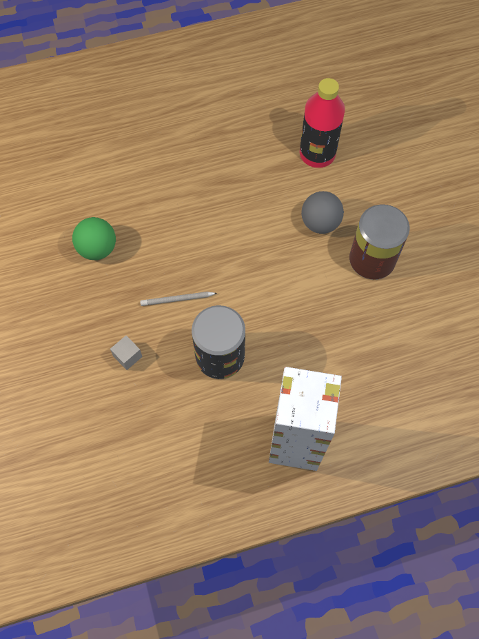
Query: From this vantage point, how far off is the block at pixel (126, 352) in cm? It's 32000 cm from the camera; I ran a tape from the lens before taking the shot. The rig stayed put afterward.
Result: That 32000 cm doesn't fit this picture. I'd estimate 109.9 cm.
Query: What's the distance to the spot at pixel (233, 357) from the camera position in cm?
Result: 104.5 cm or so.
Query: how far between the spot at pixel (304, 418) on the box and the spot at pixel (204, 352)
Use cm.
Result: That's roughly 20.6 cm.
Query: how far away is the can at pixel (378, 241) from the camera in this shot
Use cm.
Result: About 108.3 cm.
